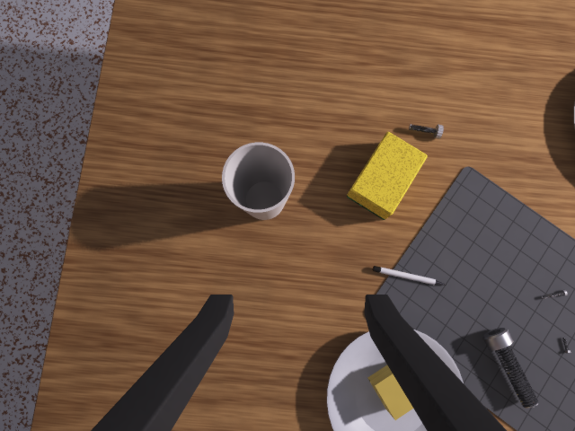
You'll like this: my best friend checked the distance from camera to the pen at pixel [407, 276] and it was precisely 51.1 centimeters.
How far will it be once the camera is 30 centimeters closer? 21.1 centimeters
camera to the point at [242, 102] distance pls 56.3 centimeters
